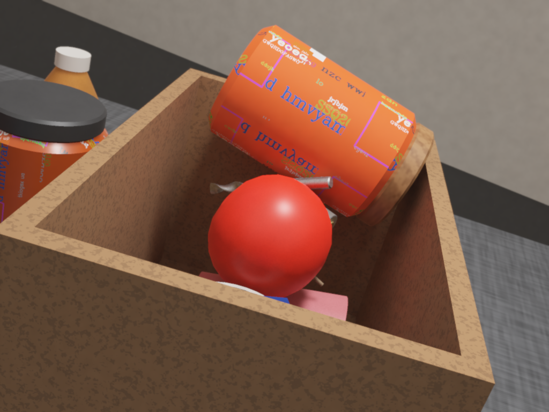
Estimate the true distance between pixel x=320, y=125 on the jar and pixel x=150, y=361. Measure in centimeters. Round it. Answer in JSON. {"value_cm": 21}
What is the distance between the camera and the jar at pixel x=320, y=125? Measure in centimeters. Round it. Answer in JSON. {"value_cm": 43}
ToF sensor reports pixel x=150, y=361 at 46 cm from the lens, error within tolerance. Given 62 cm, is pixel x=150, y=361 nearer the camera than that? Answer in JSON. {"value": true}
